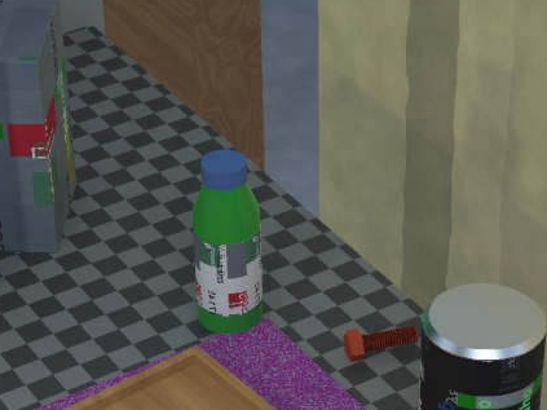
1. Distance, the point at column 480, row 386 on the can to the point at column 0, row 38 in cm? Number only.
43.8
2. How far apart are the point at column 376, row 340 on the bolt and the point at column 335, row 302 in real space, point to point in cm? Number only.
6.8
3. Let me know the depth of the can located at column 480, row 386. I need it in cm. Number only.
107.4
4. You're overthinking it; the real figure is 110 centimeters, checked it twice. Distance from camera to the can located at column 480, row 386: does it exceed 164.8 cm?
nope
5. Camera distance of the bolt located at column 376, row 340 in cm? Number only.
126.5
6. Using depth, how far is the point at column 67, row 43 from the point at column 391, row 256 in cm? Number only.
42.1
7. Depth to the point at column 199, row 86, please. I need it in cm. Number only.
247.2
